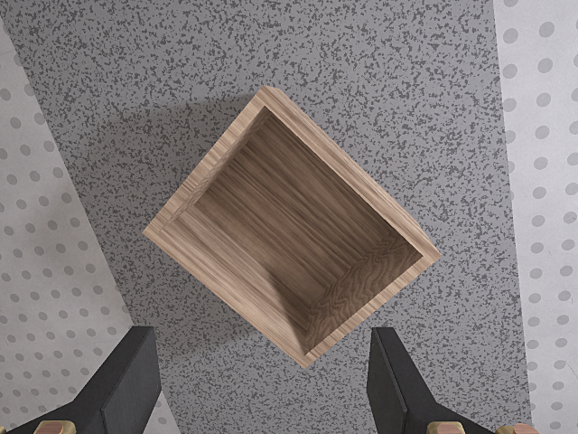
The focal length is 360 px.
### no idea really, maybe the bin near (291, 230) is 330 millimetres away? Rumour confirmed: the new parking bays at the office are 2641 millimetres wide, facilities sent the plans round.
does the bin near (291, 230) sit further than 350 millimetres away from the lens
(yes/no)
No.

